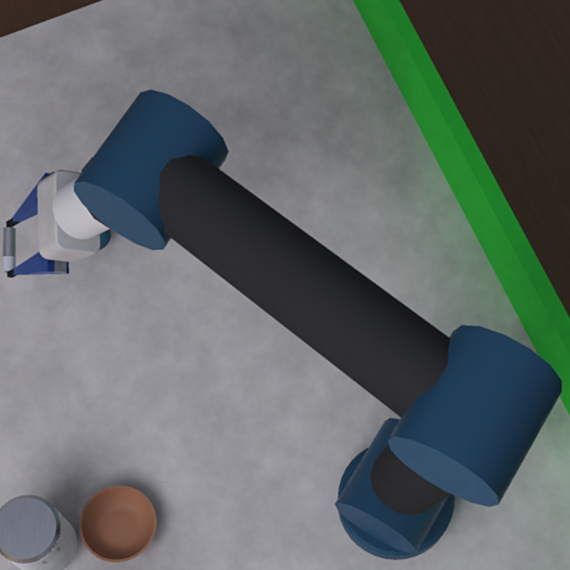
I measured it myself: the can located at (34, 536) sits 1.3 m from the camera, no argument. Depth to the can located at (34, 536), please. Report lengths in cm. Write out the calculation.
Distance = 130.0 cm, as given
Answer: 130.0 cm
